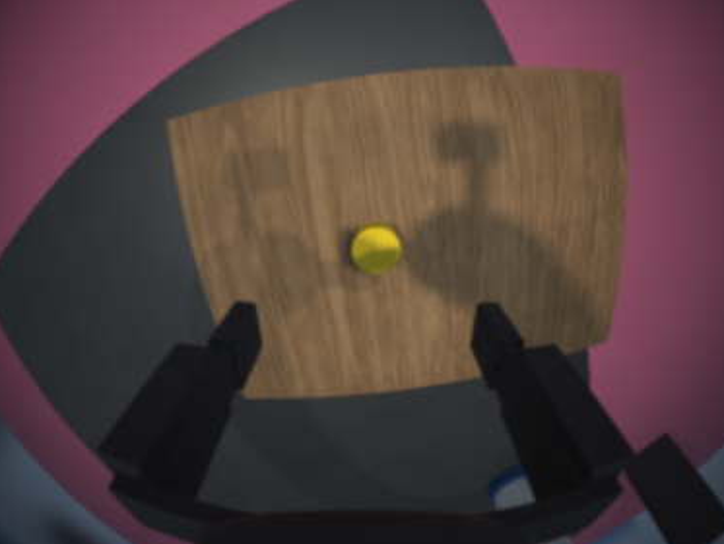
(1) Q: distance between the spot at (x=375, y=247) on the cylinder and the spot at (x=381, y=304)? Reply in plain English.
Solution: A string stretched from the spot at (x=375, y=247) on the cylinder to the spot at (x=381, y=304) would measure 6.1 centimeters.
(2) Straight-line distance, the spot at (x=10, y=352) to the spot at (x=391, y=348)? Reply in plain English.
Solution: The segment joining the spot at (x=10, y=352) and the spot at (x=391, y=348) has a length of 266.3 centimeters.
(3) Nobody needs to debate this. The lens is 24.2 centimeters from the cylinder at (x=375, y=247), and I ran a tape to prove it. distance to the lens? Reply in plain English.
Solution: Along the camera's viewing axis, the cylinder at (x=375, y=247) is 24.2 centimeters out.
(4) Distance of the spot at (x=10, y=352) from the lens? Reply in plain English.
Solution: The spot at (x=10, y=352) has a depth from the camera of 128.9 centimeters.
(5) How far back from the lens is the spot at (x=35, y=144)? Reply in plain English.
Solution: Measured from the camera, the spot at (x=35, y=144) is 81.5 centimeters away.
